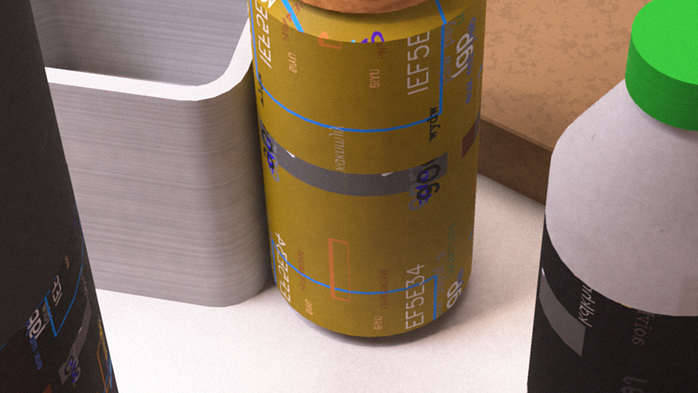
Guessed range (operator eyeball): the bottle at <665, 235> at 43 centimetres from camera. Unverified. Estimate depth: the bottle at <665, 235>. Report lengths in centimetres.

I'd say 33.1cm.

